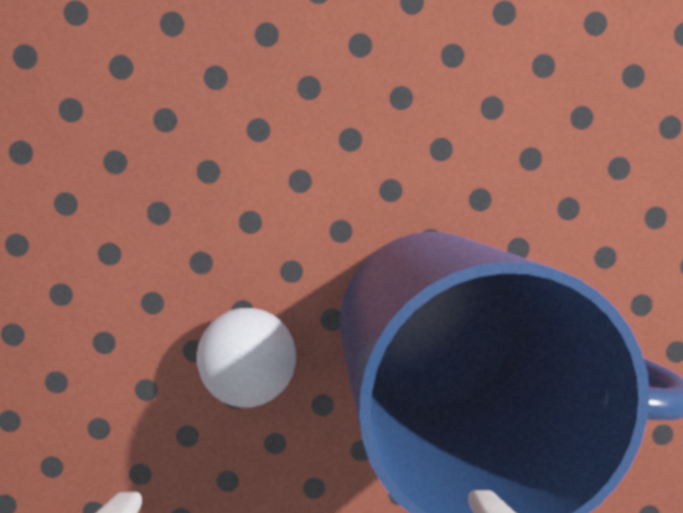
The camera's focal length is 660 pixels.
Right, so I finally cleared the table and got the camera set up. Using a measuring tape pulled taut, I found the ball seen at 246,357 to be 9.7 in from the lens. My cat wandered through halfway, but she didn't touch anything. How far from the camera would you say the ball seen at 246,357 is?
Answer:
9.7 in.
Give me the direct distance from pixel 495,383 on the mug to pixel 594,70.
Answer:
5.5 in.
